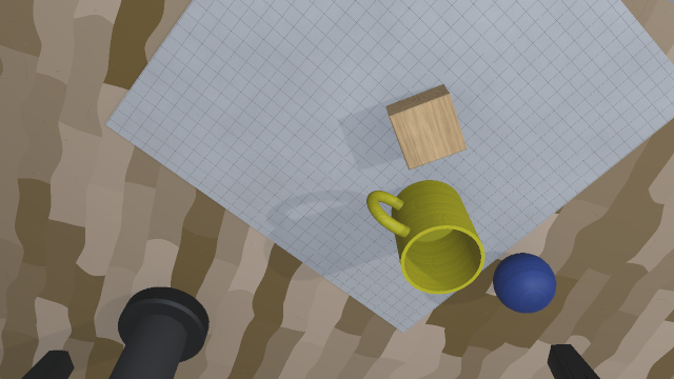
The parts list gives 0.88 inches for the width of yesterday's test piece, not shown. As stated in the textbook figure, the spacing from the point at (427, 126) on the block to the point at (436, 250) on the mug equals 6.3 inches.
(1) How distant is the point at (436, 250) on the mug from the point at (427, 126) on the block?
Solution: 6.3 inches
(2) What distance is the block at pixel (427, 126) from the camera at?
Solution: 19.9 inches
